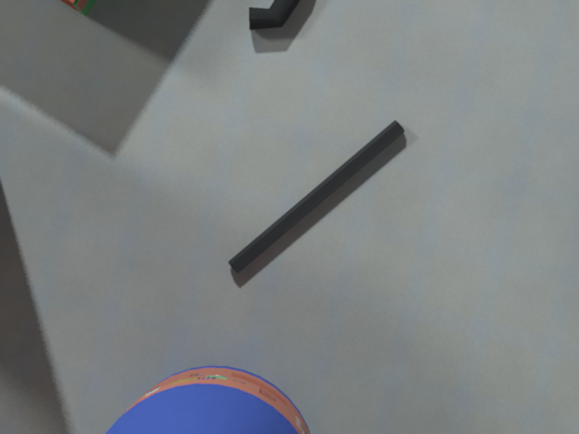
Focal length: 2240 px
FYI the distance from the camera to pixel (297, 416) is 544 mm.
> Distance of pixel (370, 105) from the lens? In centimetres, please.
about 57.5 cm
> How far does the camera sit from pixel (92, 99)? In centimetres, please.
about 57.5 cm
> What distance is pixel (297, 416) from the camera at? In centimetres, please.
54.4 cm
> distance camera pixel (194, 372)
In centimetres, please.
about 54.4 cm
